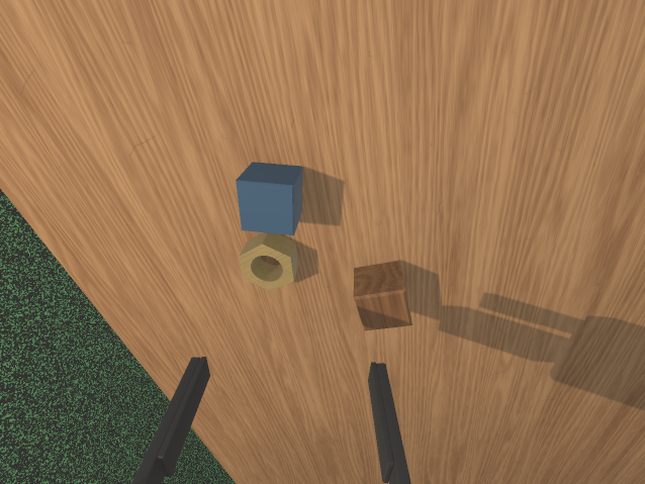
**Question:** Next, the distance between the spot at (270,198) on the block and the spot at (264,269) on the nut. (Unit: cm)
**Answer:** Around 6.7 cm.

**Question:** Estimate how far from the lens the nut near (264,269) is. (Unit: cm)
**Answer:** Around 19.8 cm.

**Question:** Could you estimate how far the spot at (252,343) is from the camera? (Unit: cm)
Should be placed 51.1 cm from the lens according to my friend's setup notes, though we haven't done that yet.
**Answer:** Around 25.4 cm.

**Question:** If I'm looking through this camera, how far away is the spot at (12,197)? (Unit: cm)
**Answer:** Around 19.5 cm.

